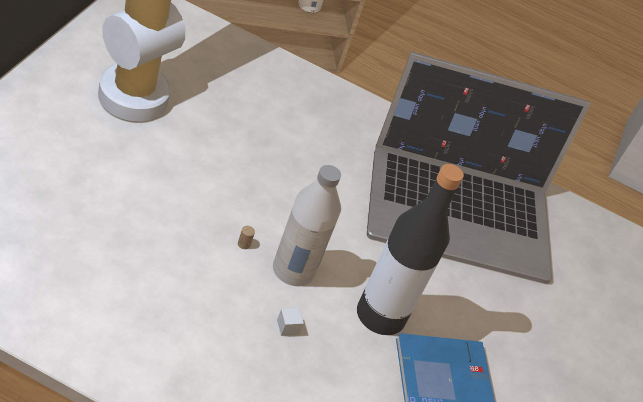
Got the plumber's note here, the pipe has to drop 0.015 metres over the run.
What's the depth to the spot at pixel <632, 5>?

about 4.01 metres

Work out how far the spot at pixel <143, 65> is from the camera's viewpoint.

about 1.57 metres

